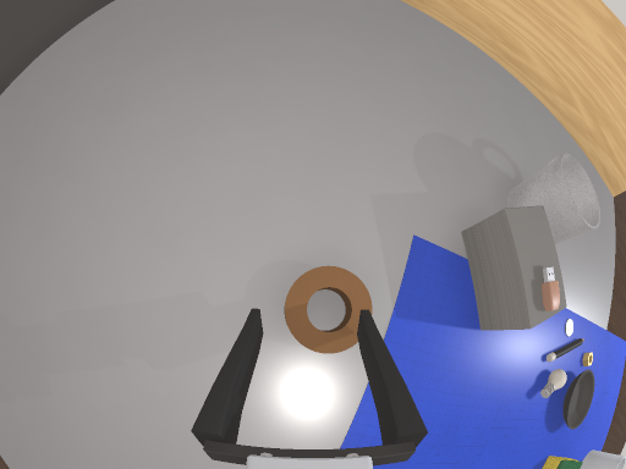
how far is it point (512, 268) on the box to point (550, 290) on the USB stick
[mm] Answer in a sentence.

Measured in 3D, the distance from point (512, 268) on the box to point (550, 290) on the USB stick is 39 mm.

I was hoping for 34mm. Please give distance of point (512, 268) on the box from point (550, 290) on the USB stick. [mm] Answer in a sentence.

A straight line from point (512, 268) on the box to point (550, 290) on the USB stick would be 39 mm long.

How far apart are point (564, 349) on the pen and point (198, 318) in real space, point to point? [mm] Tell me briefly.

Point (564, 349) on the pen and point (198, 318) are 402 mm apart.

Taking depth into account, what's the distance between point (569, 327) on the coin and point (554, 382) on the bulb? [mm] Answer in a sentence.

Taking depth into account, point (569, 327) on the coin and point (554, 382) on the bulb are 85 mm apart.

